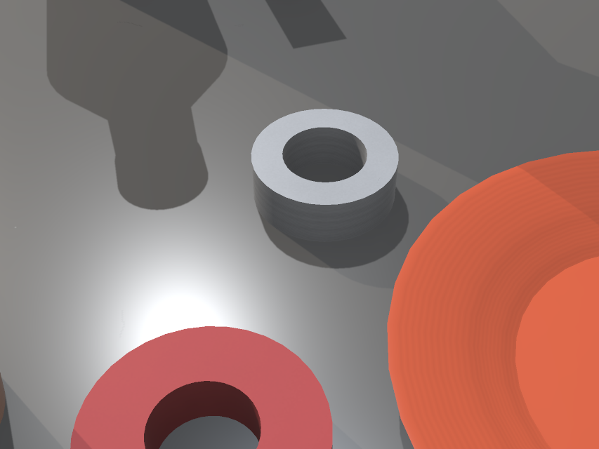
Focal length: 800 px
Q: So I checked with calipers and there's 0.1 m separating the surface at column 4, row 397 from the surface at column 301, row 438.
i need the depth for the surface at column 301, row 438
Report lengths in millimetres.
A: 225 millimetres
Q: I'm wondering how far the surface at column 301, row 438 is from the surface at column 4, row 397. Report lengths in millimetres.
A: 100 millimetres
